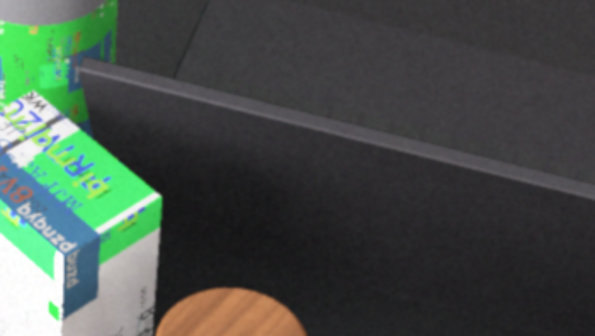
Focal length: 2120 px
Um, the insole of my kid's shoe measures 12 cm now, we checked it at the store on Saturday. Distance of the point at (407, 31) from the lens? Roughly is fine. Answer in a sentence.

I'd estimate 133 cm.

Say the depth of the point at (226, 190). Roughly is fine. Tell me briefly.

Depth: 112 cm.

